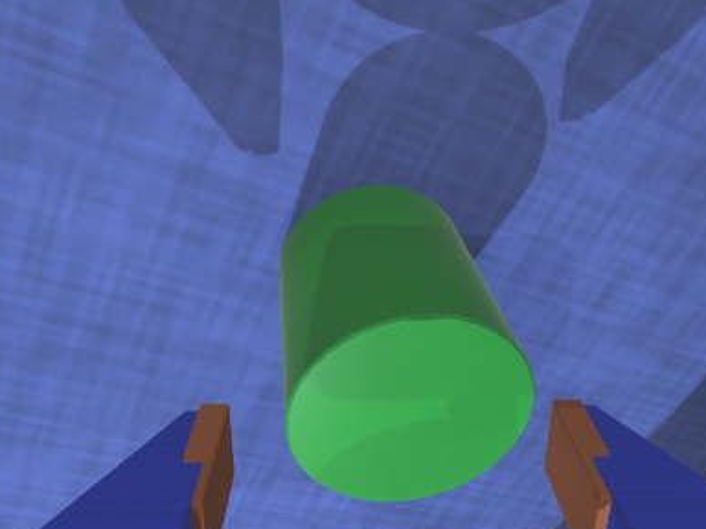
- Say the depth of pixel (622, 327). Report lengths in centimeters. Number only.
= 24.1
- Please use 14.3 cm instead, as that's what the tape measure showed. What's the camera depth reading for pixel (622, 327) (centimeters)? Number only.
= 14.3
